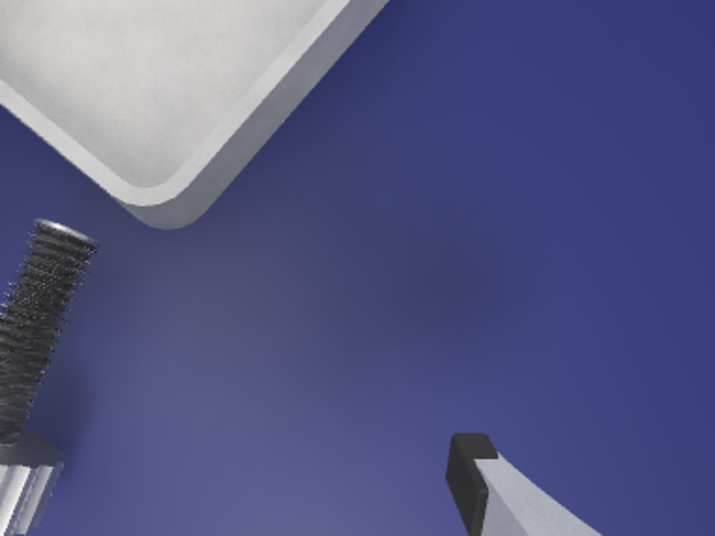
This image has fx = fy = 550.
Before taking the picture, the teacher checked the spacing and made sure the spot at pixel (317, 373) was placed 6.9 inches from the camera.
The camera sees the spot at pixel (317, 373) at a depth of 6.9 inches.
